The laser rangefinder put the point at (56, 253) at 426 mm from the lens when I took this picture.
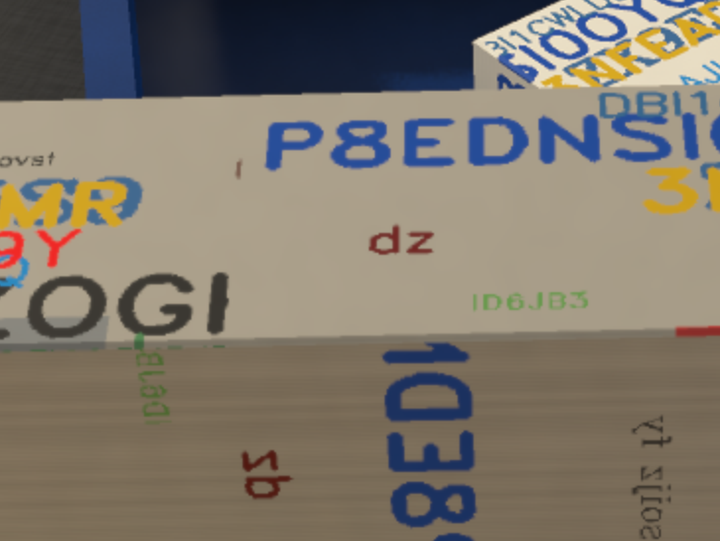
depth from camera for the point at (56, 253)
426 mm

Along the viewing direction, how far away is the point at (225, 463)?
roughly 422 mm

